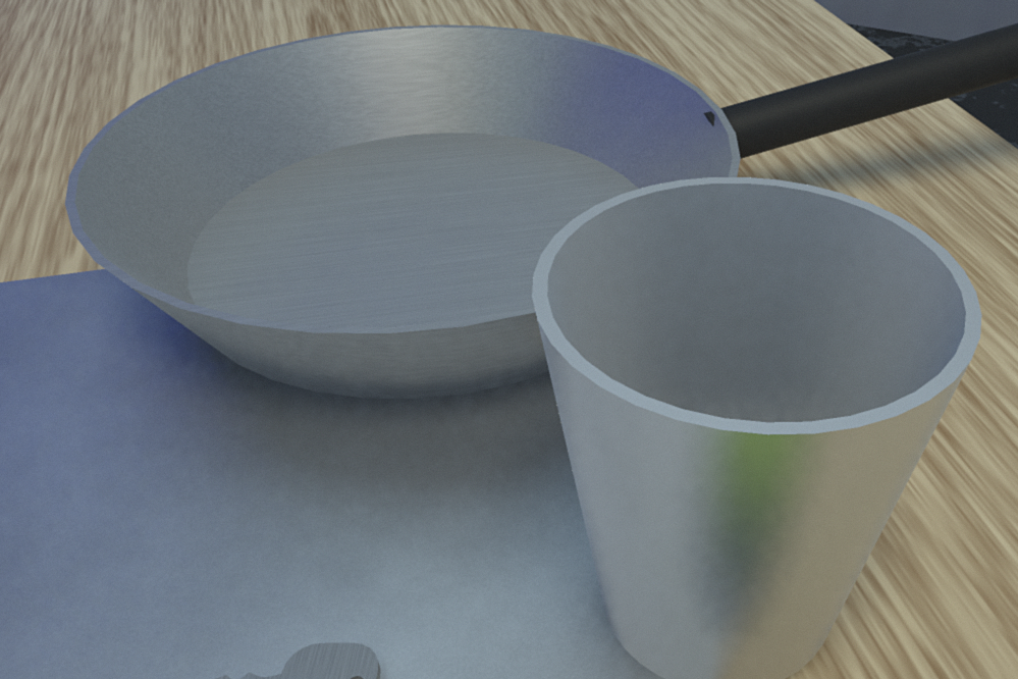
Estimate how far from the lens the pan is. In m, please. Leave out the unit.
0.414
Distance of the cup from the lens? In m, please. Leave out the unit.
0.245
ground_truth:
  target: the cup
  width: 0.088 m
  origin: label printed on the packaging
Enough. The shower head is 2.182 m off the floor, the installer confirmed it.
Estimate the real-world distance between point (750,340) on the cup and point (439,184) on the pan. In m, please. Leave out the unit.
0.241
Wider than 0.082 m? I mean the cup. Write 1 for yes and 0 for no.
1
